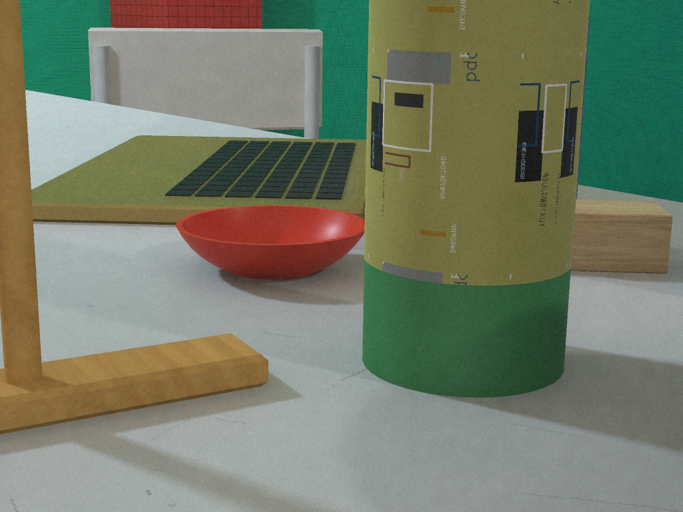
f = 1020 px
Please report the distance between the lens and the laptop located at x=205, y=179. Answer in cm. Maybe 70.1 centimetres.
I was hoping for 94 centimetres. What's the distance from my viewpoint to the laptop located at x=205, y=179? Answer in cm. It's 70.1 centimetres away.
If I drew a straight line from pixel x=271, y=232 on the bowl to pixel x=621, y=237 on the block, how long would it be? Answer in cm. Straight line: 18.2 centimetres.
